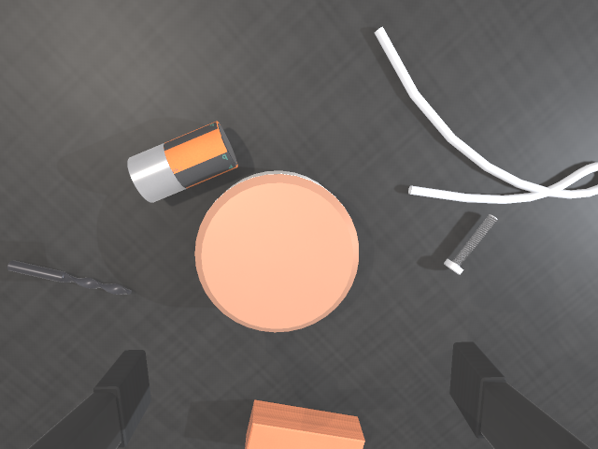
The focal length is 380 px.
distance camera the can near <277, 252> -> About 190 mm
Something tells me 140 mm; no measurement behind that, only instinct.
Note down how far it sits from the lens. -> About 190 mm
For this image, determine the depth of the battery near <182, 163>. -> About 187 mm
